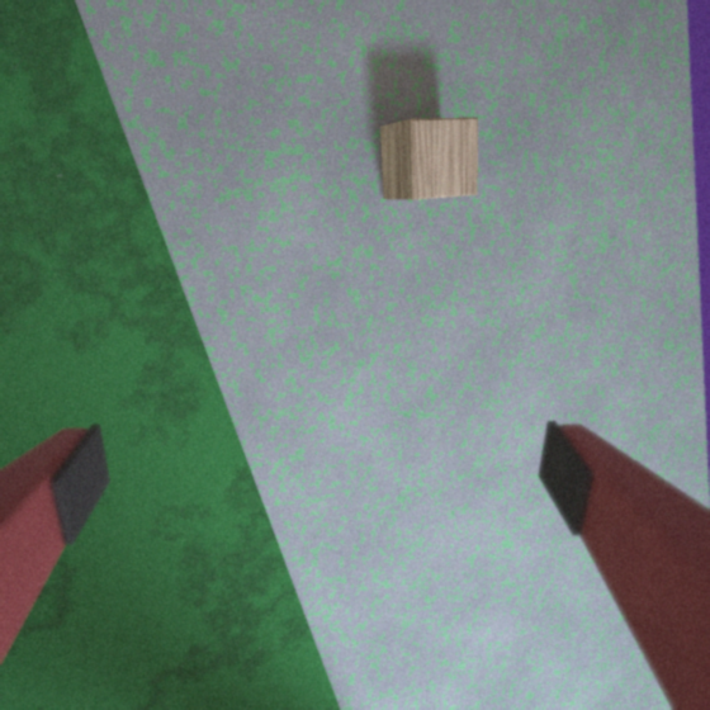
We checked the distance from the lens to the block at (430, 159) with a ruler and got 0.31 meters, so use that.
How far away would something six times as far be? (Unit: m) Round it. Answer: It works out to 1.86 meters.
